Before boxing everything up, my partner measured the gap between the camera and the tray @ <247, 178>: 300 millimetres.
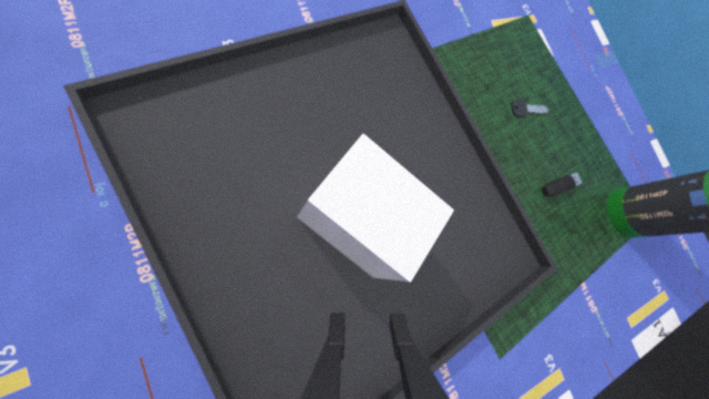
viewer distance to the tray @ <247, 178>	300 millimetres
